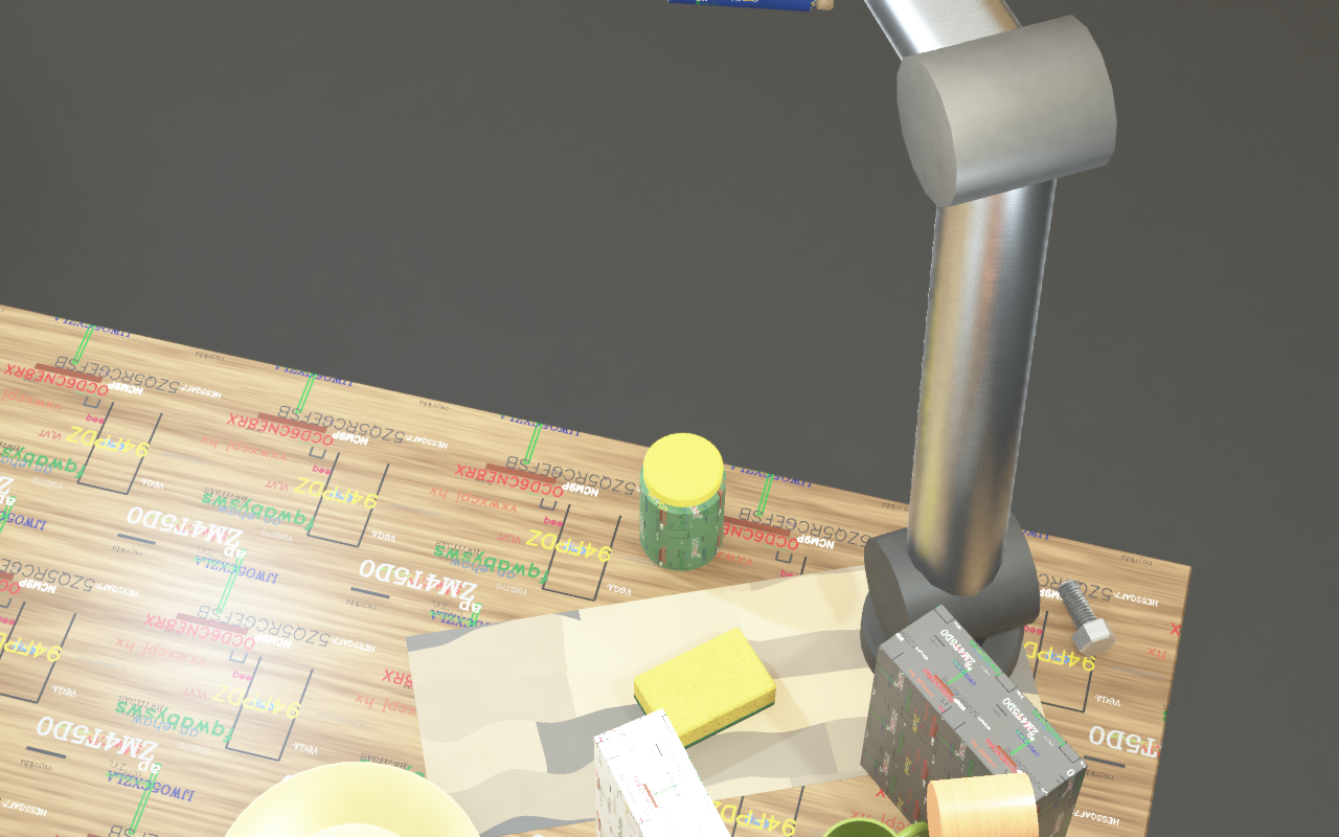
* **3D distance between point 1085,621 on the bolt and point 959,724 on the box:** 31 centimeters
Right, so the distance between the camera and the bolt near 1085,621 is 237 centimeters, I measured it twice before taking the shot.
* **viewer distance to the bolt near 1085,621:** 237 centimeters
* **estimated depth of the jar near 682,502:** 232 centimeters
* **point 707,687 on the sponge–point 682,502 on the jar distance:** 16 centimeters
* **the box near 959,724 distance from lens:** 210 centimeters
